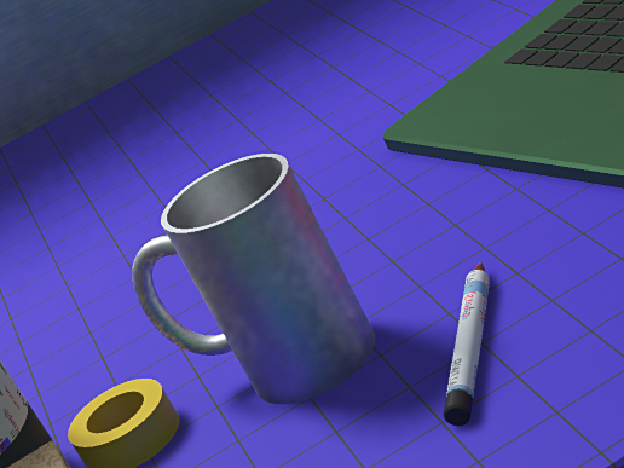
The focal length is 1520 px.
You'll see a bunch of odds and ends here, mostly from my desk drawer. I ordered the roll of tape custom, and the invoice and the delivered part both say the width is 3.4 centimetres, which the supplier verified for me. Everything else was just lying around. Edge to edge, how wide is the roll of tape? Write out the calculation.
Actual size = 3.4 cm (from the question)
There's nothing to calculate: the width is 3.4 cm.
